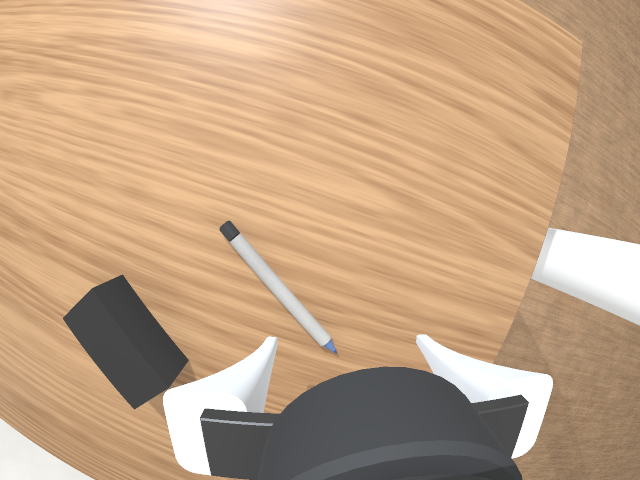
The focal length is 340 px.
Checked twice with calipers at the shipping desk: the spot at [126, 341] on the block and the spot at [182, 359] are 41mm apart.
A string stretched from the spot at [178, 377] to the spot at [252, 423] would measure 150mm.
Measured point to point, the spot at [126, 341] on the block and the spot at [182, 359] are 41mm apart.
